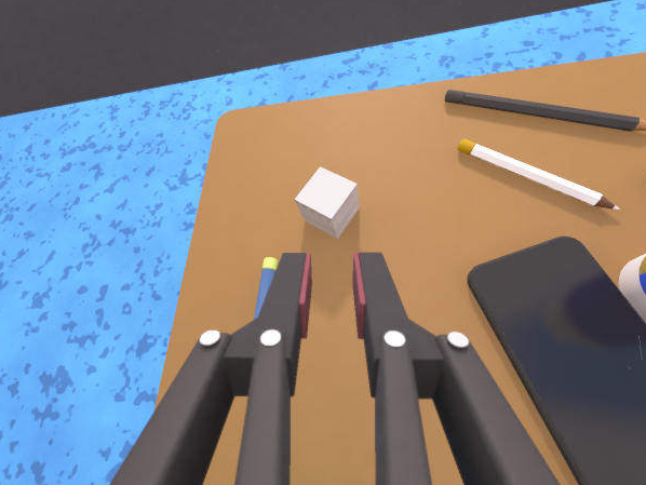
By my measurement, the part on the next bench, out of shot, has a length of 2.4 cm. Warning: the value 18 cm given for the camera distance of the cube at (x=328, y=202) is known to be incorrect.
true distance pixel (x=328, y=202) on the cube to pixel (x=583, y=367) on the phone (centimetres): 17
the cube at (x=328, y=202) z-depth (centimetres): 19
